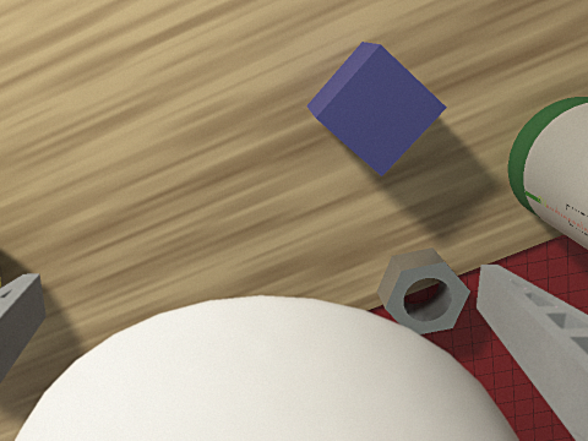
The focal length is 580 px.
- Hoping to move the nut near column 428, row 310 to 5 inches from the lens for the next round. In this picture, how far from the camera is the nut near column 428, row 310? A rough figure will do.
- ~10 inches.
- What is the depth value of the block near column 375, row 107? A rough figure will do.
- ~8 inches.
